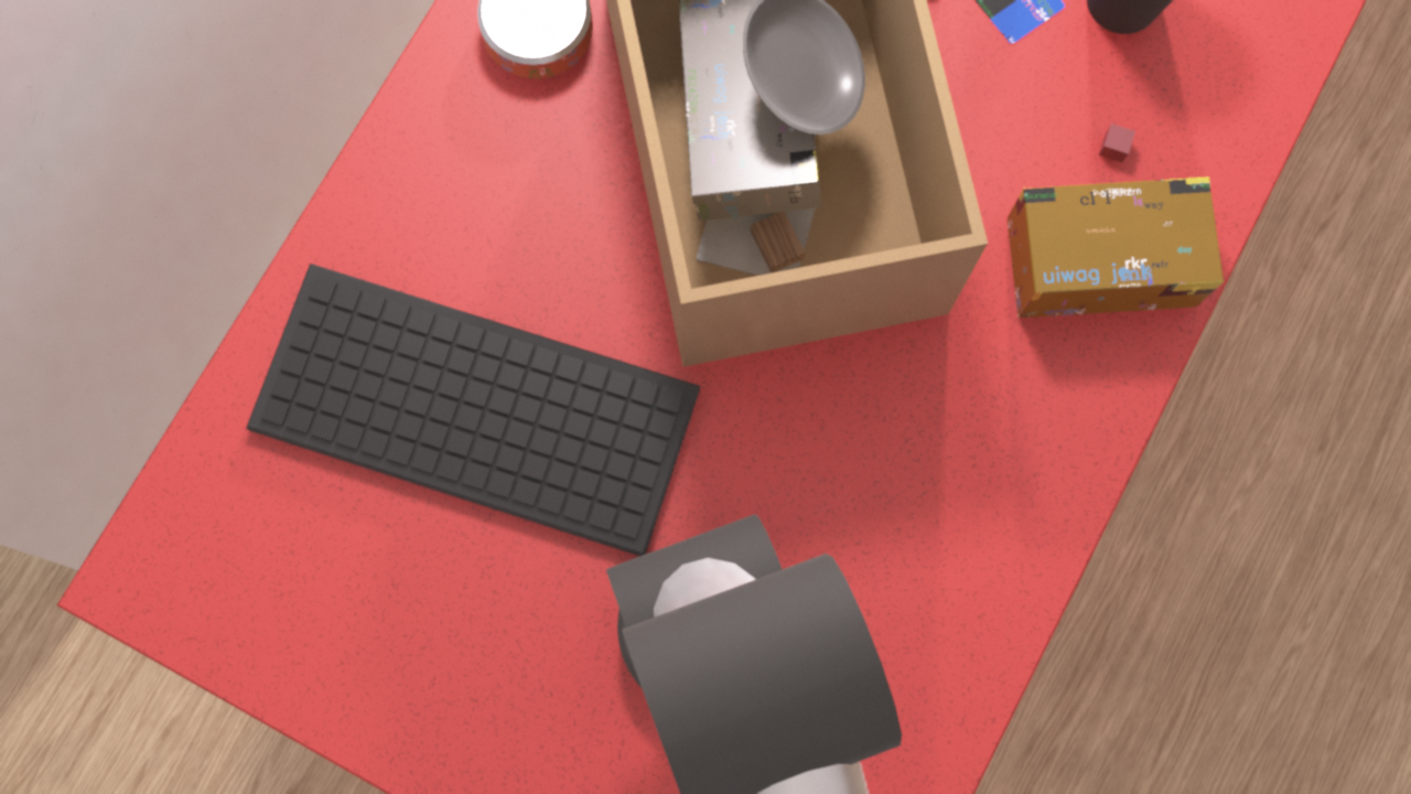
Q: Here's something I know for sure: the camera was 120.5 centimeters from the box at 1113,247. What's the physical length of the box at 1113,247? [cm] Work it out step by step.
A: Depth = 120.5 cm, as given
Endpoints: (1011, 253), (1217, 241)
Size in the image = √((1217 − 1011)² + (253 − 241)²) = 206 px
Focal length ≈ 1690 px
Real size = depth × size in the image / focal length = 120.5 × 206 / 1690 = 14.7 cm
